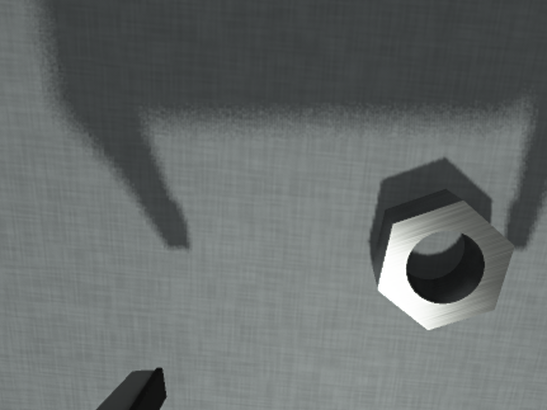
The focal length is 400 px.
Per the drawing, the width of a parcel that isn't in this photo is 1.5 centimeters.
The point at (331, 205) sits 14.2 centimeters from the camera.
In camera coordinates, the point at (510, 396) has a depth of 14.7 centimeters.
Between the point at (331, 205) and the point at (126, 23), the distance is 8.9 centimeters.
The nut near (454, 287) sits 13 centimeters from the camera.
